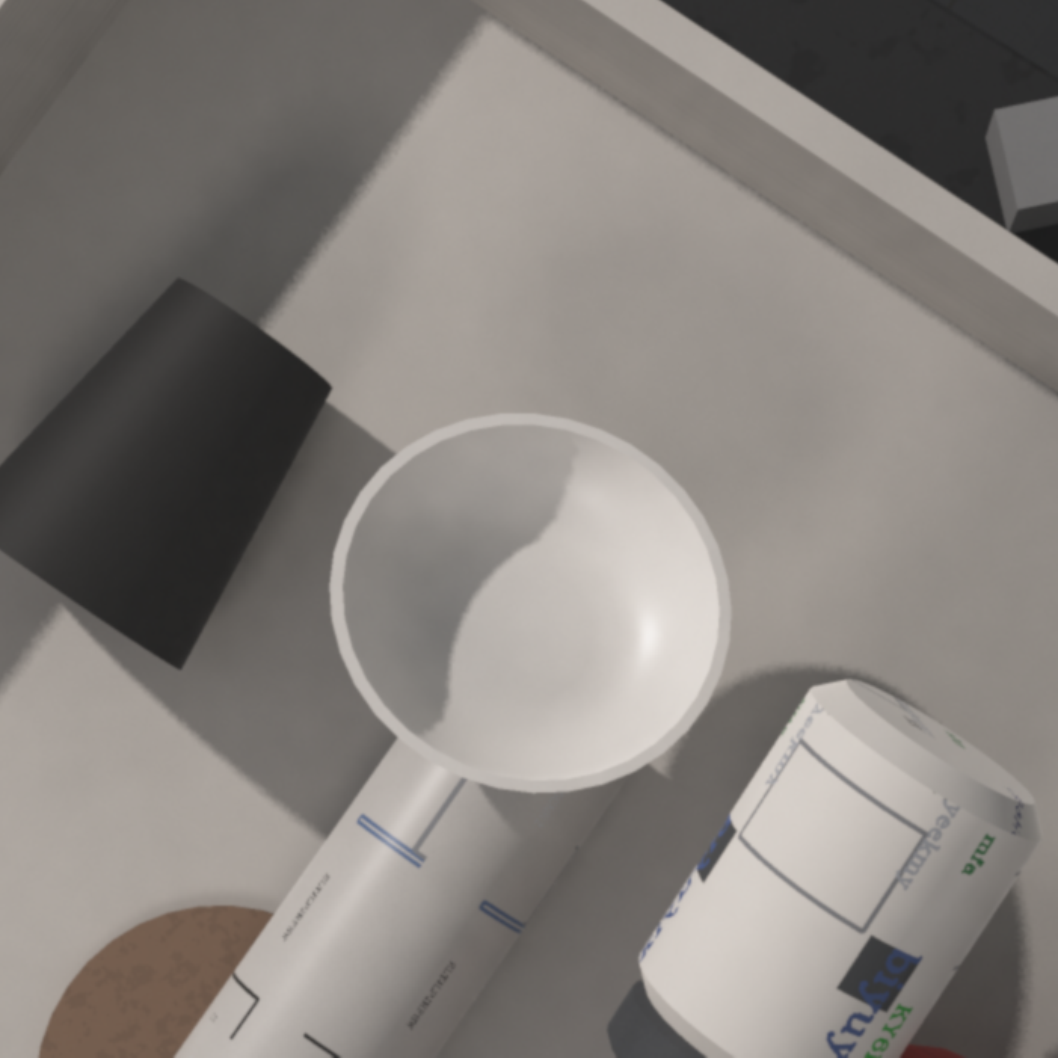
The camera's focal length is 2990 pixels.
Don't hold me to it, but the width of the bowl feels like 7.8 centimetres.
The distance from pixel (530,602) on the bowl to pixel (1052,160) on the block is 18.2 centimetres.
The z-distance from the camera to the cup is 72.8 centimetres.
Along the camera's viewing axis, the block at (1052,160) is 77.9 centimetres out.
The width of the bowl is 9.6 centimetres.
